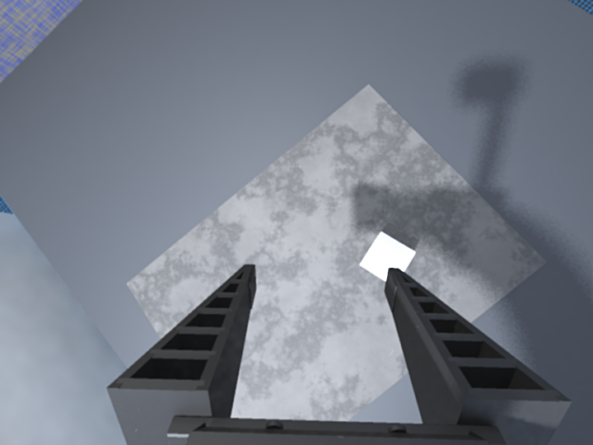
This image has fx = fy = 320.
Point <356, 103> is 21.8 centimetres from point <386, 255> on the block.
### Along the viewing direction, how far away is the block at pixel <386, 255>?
36.2 centimetres

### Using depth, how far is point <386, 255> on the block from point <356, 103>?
21.8 centimetres

